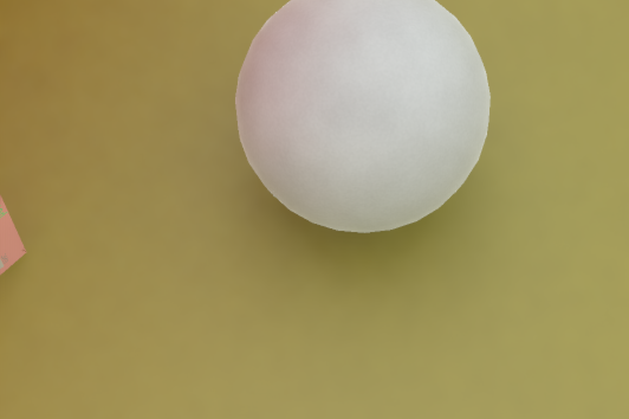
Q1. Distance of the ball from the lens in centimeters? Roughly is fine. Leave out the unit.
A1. 42

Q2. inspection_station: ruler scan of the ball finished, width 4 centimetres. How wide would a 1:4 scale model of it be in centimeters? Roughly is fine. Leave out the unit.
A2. 1

